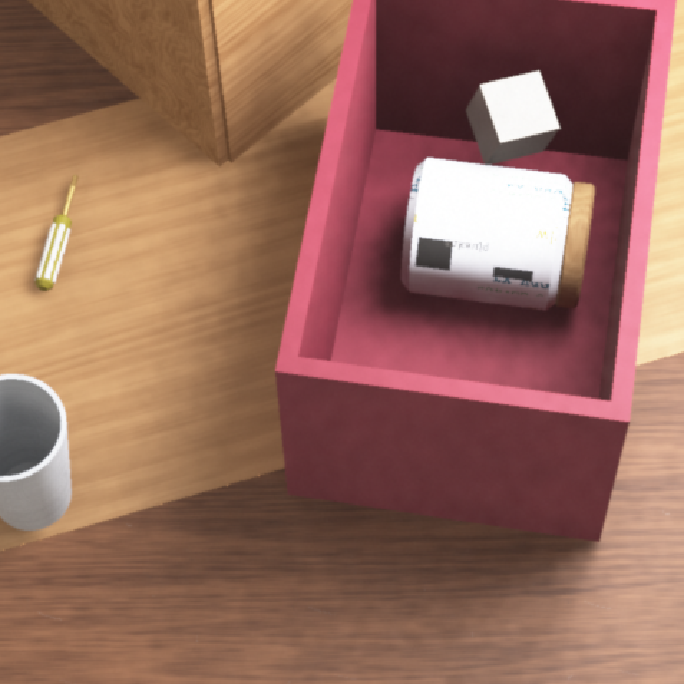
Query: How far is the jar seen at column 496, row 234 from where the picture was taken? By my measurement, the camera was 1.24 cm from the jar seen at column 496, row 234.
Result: I think there's been a mix-up: it looks like 1.24 metres, not 1.24 cm.
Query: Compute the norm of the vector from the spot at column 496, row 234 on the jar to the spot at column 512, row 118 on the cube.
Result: I get 0.08 metres.
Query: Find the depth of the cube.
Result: Roughly 1.24 metres from the viewpoint.
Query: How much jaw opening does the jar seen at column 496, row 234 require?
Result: About 0.12 metres across.
